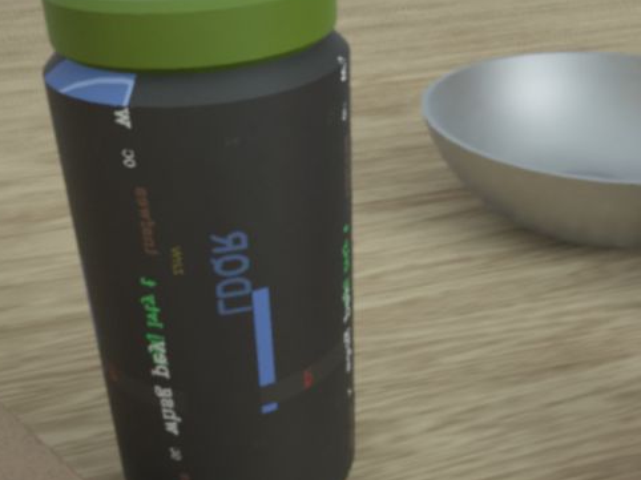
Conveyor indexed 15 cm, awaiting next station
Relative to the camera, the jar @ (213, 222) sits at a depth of 17.3 cm.
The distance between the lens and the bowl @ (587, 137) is 43.7 cm.
